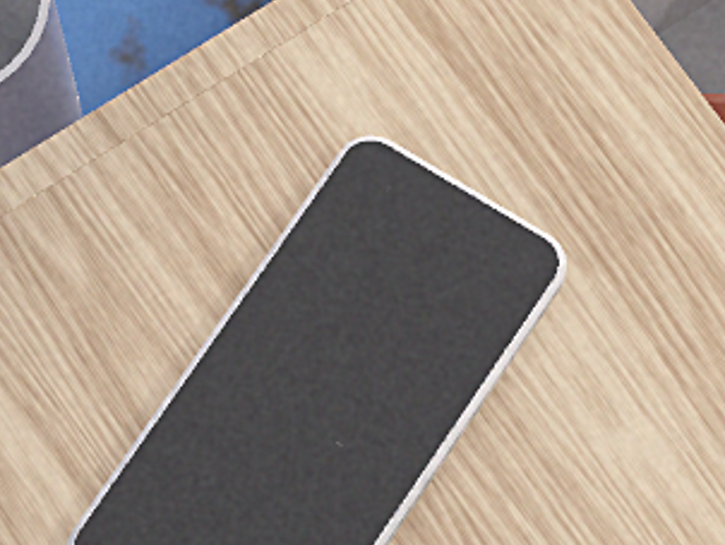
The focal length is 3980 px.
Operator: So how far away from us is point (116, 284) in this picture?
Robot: 44in
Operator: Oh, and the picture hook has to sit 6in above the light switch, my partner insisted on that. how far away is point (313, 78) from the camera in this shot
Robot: 45in
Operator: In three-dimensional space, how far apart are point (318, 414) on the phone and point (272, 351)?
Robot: 1in
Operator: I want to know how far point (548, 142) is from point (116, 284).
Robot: 5in
